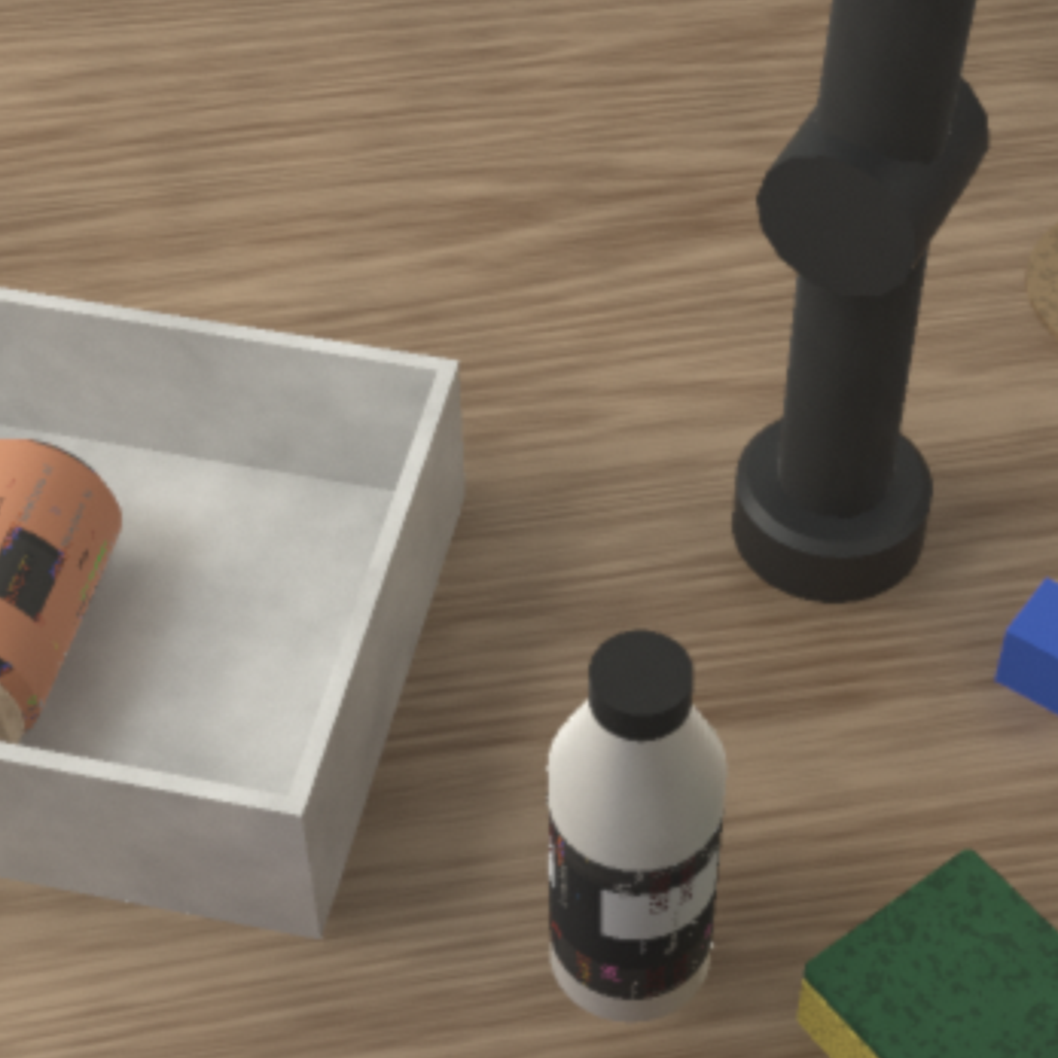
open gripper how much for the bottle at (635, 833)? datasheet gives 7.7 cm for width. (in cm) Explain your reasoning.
Real size = 7.7 cm, as given
So the width is 7.7 cm.
